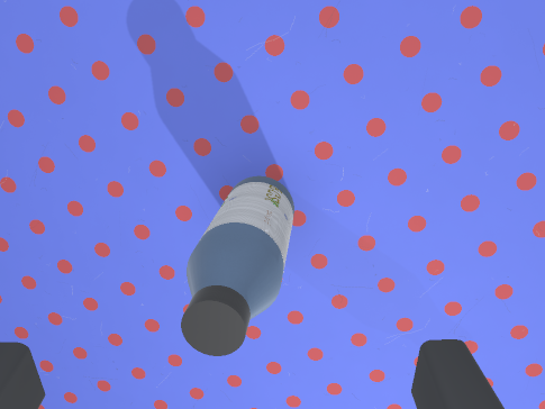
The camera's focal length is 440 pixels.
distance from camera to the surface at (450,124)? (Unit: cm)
~30.2cm
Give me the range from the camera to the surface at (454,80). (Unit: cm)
~29.2cm
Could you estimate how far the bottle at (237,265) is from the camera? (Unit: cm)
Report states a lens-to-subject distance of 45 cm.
45cm
